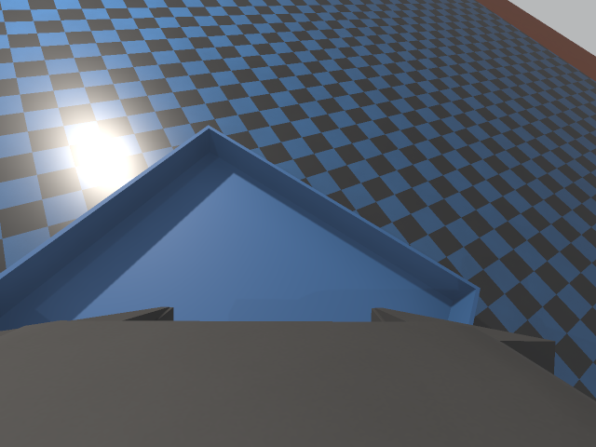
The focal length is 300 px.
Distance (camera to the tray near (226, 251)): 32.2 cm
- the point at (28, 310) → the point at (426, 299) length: 39 cm
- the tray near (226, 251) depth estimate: 32.2 cm
